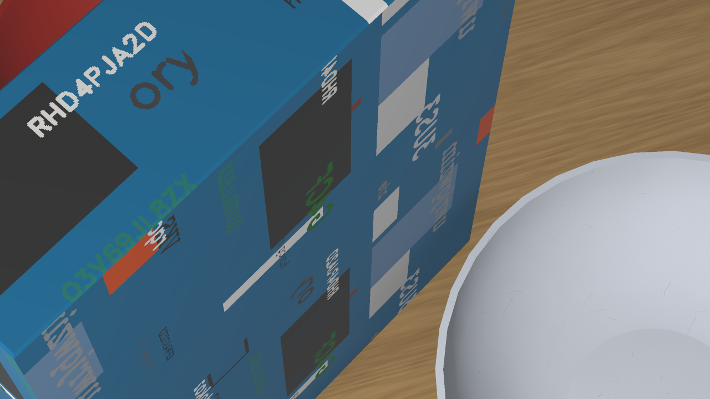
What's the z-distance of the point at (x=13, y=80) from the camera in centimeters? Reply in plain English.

The point at (x=13, y=80) is at a depth of 41.8 cm.

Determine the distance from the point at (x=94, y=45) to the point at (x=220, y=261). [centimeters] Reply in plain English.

The vector from the point at (x=94, y=45) to the point at (x=220, y=261) has a length of 7.5 cm.

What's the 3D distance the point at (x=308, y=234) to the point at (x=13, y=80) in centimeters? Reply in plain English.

In the real scene, the point at (x=308, y=234) and the point at (x=13, y=80) are separated by 12.4 cm, point to point.

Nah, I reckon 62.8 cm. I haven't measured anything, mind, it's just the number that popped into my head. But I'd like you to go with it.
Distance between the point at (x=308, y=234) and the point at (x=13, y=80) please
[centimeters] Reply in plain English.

Measured in 3D, the distance from the point at (x=308, y=234) to the point at (x=13, y=80) is 12.4 cm.

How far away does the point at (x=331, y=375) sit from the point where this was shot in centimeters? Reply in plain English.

The range from the camera to the point at (x=331, y=375) is 66.8 cm.

